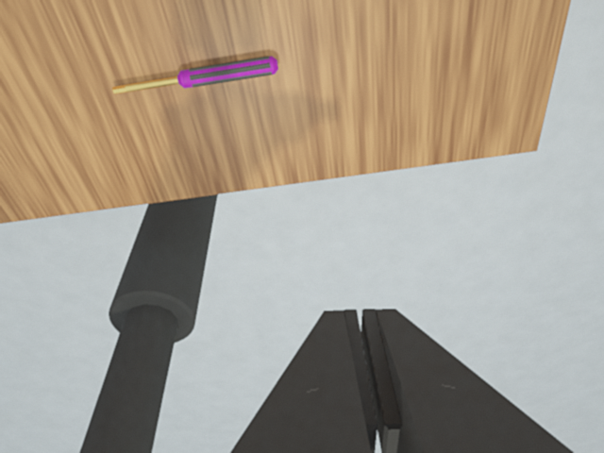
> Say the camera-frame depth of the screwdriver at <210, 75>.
32.4cm
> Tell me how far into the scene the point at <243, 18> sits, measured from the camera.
31.3cm
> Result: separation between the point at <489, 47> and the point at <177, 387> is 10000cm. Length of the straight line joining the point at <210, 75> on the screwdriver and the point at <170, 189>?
11.9cm
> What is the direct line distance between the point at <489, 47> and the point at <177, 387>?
It looks closer to 169.2cm, so I'd double-check that 10000cm.
